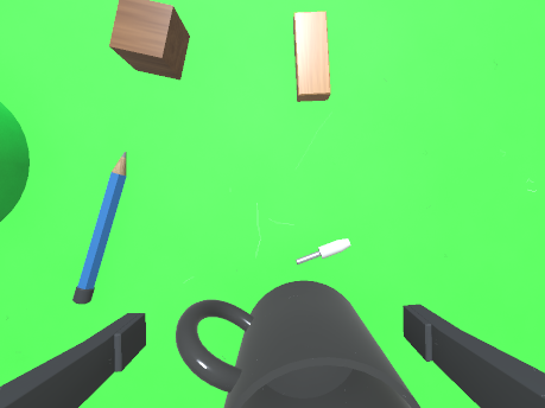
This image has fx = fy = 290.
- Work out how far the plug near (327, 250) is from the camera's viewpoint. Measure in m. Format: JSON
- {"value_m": 0.198}
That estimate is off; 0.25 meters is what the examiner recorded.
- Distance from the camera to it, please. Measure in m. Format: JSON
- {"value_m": 0.25}
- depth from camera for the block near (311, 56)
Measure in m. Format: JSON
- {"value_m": 0.241}
